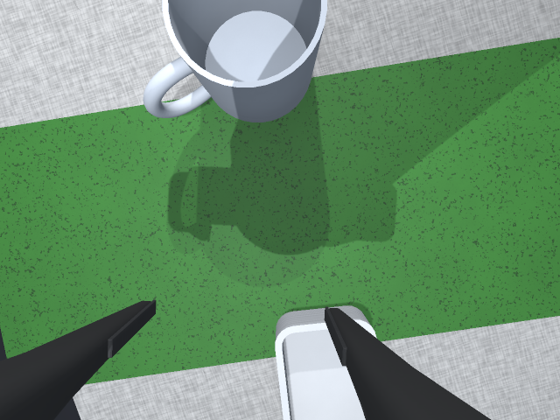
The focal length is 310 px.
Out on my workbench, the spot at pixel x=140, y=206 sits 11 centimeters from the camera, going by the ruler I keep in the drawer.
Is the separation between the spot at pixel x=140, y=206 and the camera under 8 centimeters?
no
